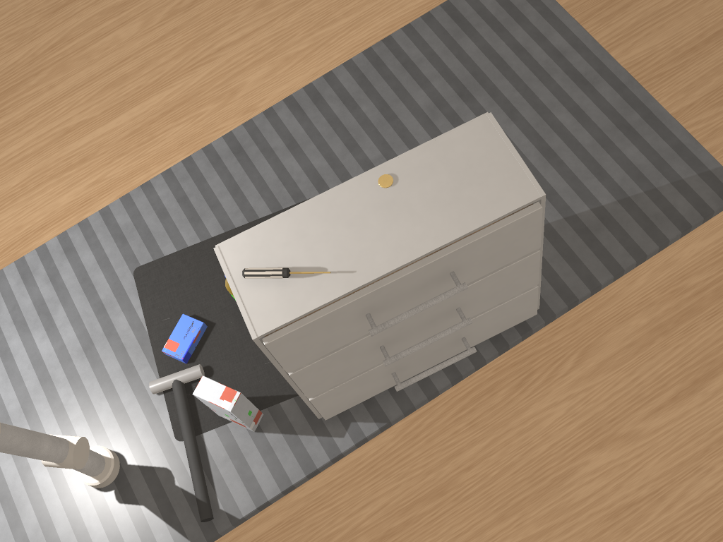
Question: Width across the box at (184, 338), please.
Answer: 0.06 m

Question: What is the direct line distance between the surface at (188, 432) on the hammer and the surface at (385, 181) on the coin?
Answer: 0.69 m

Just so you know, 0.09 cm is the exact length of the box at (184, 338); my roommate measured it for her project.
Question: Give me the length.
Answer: About 0.09 m, going by the photo. Is 0.09 cm a typo?

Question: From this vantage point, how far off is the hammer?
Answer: 1.69 m

